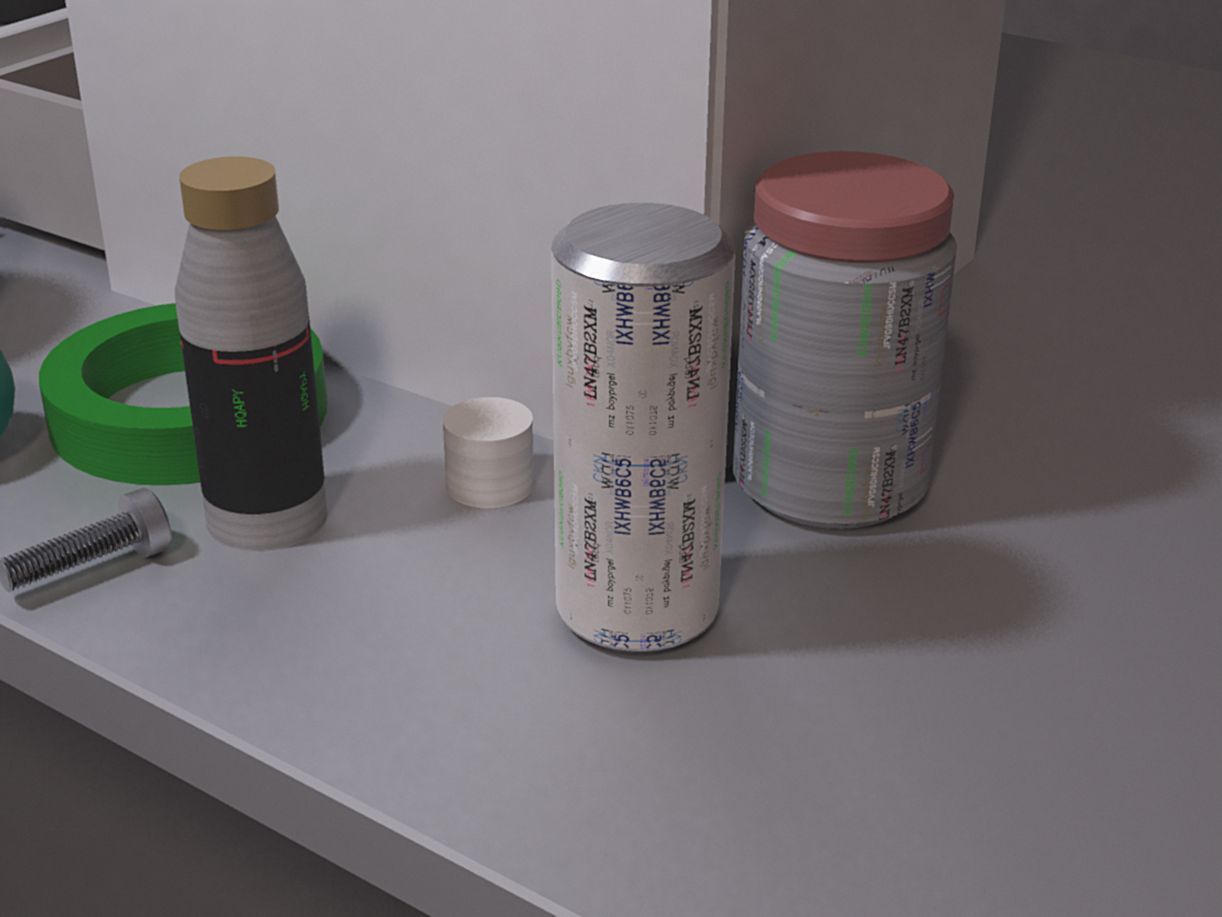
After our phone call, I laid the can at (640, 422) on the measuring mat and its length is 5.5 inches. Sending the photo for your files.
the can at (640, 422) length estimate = 5.5 inches
